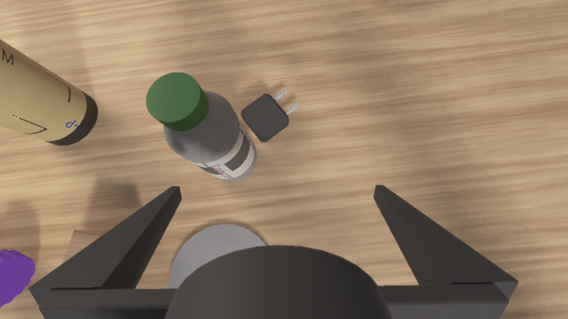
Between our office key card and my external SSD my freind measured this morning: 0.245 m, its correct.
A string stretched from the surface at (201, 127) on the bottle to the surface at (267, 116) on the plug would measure 0.093 m.
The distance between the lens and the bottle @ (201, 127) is 0.15 m.
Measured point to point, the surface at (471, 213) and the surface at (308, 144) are 0.153 m apart.
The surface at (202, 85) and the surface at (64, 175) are 0.166 m apart.
